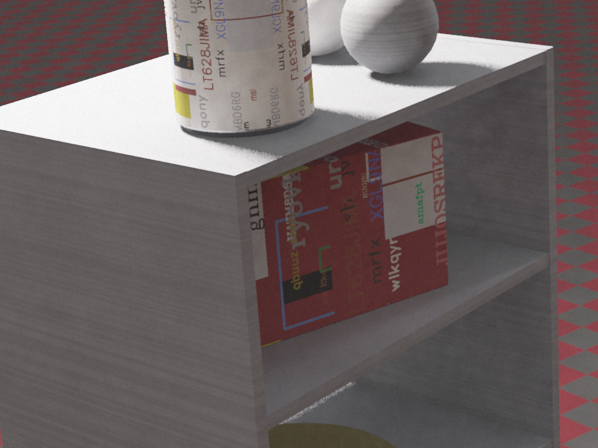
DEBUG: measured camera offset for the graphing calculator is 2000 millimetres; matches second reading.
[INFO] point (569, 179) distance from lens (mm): 2407
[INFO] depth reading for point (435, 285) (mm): 960
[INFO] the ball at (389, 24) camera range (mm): 899
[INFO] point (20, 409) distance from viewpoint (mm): 943
